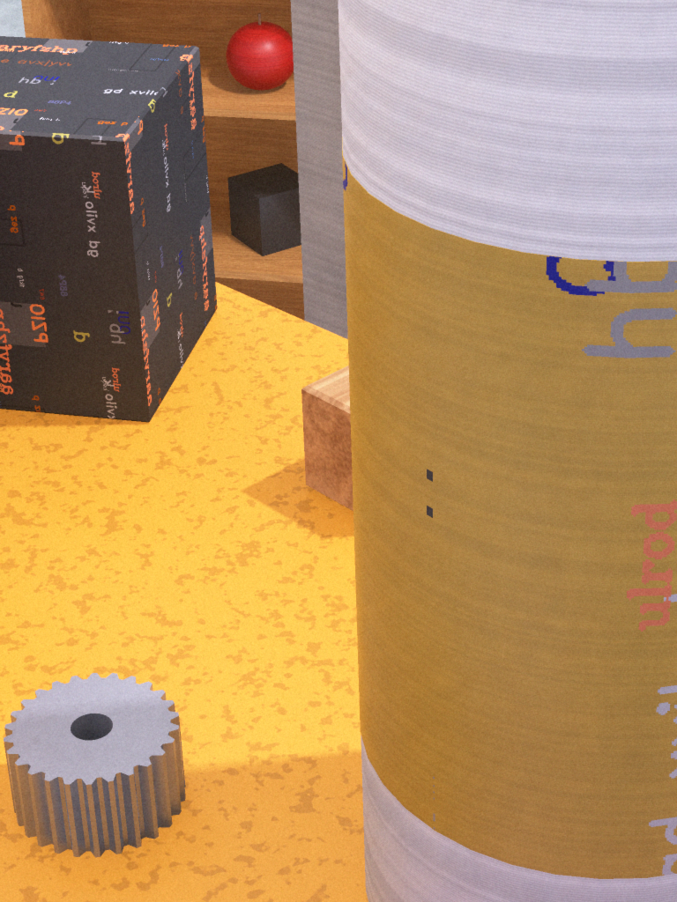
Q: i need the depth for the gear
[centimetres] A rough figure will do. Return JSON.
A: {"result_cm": 40}
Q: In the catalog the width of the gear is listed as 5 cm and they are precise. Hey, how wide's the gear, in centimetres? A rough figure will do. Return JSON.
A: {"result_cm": 5}
